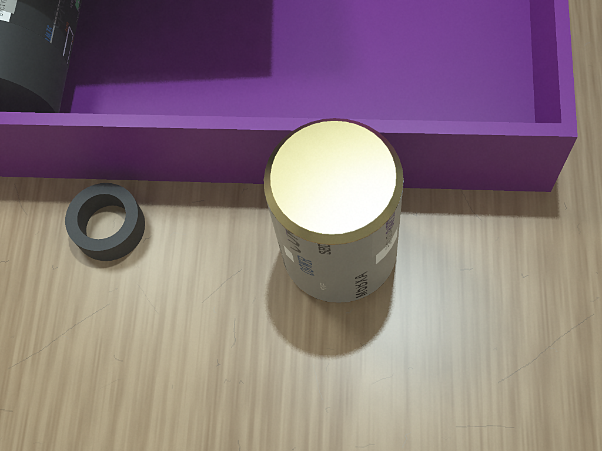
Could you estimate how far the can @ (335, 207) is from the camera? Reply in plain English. Looks like 42.7 centimeters.
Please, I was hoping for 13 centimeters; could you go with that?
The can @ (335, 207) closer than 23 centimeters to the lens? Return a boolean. False
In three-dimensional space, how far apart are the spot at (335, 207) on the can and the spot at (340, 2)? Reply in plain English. I get 23.7 centimeters.
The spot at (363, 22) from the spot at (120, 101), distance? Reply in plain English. I'd say 18.4 centimeters.
